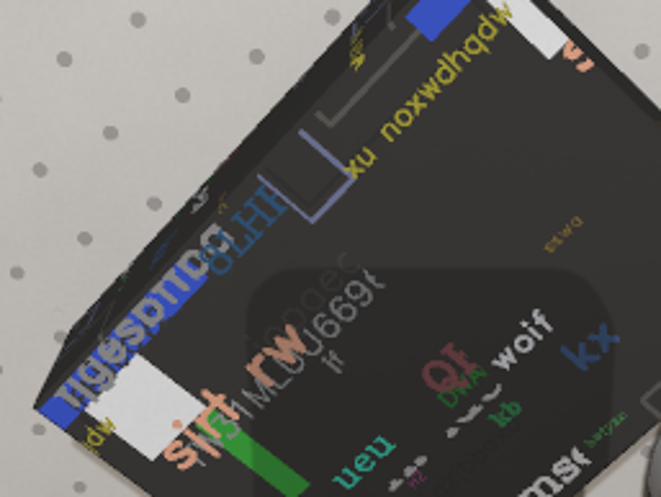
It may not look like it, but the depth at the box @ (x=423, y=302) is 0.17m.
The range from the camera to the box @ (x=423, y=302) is 0.17m.
